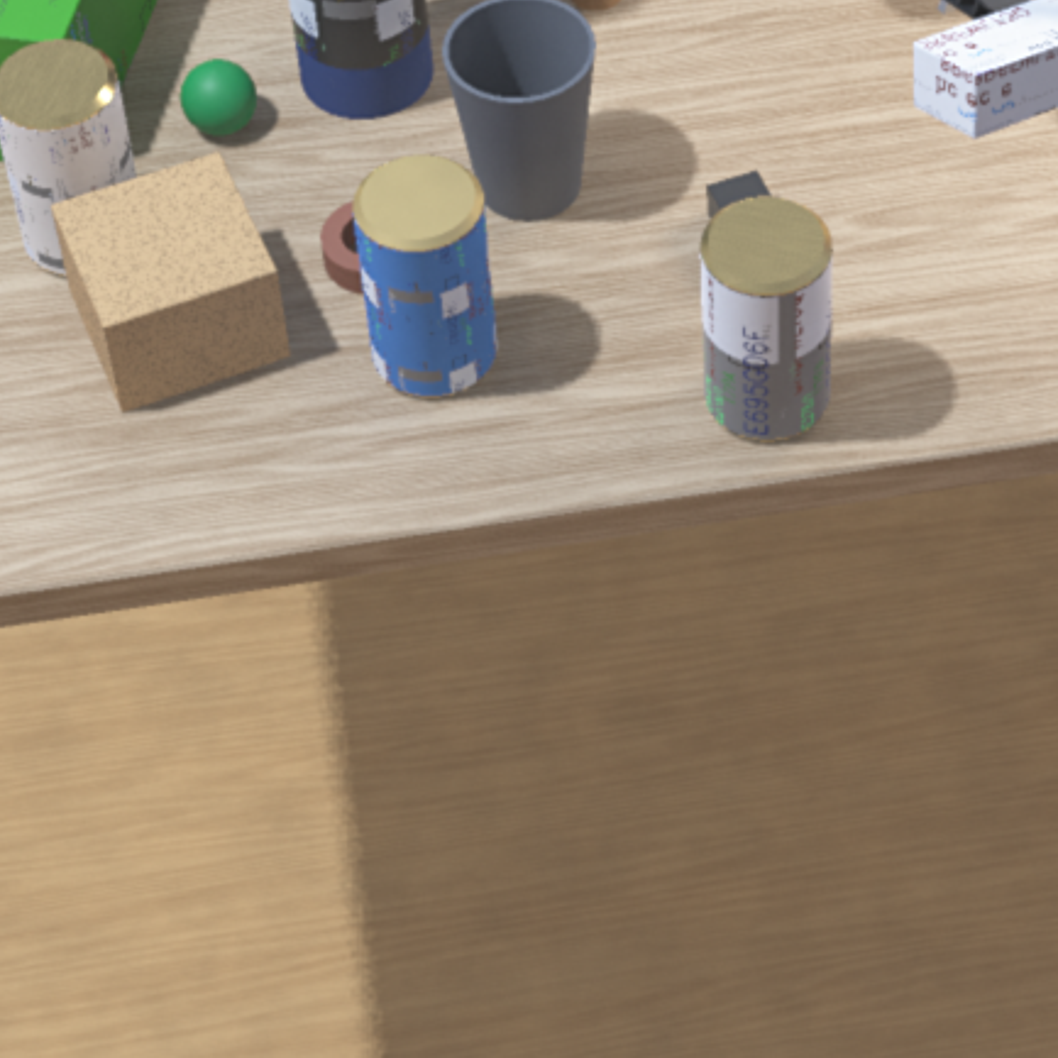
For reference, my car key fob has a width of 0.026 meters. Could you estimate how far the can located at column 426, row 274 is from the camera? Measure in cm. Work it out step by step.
Actual size ≈ 6.5 cm
Opposite edges: (362, 284), (490, 268)
Size in pixels = √((490 - 362)² + (284 - 268)²) = 129 px
Focal length ≈ 3530 px
Depth = focal length · actual size / size in pixels = 3530 · 6.5 / 129 = 177.9 cm
